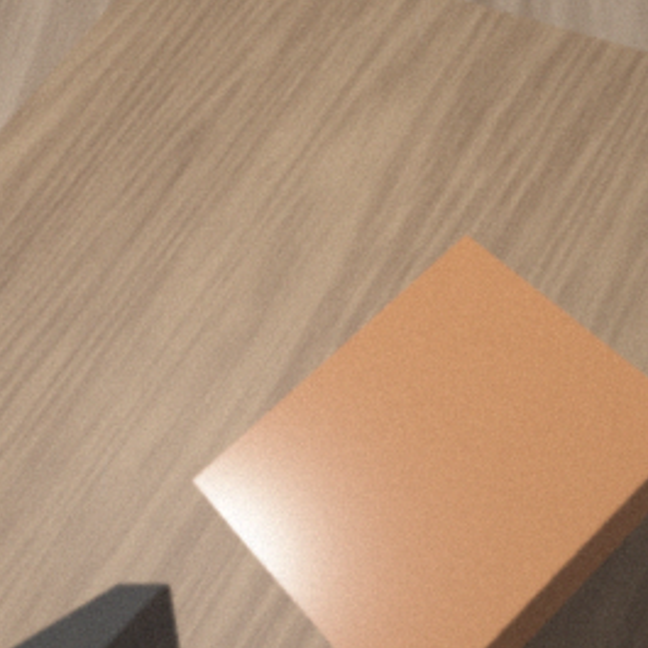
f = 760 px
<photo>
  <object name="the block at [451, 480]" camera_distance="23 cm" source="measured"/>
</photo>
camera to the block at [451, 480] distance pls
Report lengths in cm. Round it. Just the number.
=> 23
